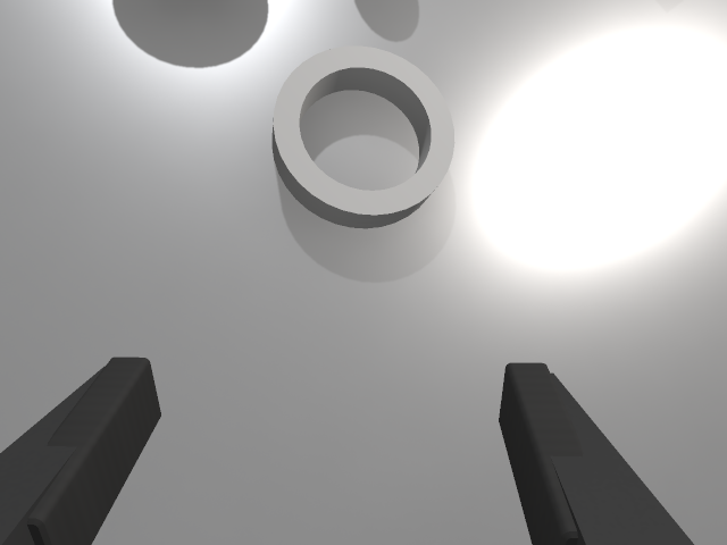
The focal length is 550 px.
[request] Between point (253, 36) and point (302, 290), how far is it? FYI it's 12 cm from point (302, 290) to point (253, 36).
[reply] Based on your figure, 12 cm.
